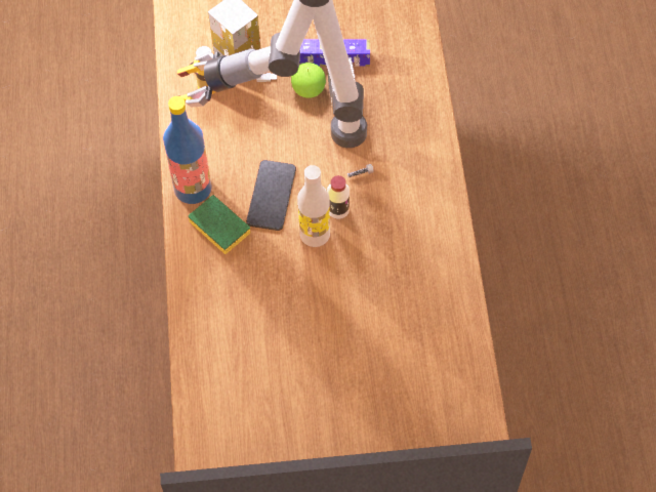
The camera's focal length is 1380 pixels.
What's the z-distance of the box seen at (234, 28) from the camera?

9 ft

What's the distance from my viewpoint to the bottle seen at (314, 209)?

8.5 ft

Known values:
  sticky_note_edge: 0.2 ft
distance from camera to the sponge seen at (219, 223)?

8.9 ft

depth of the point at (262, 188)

9 ft

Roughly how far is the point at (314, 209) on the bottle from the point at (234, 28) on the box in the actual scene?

1.4 ft

